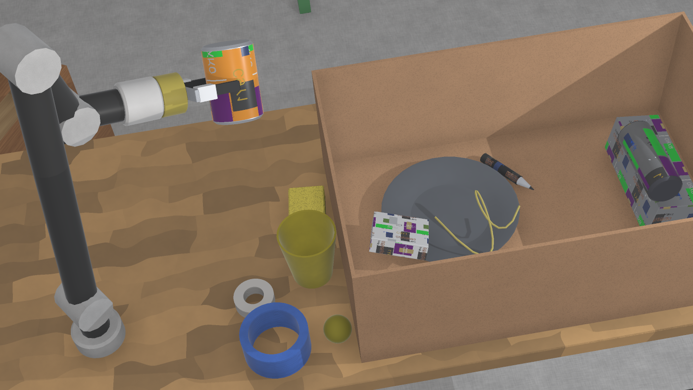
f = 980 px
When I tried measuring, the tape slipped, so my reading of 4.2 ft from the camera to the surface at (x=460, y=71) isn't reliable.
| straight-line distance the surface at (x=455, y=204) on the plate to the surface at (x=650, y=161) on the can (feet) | 1 |
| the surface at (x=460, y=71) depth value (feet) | 5.2 |
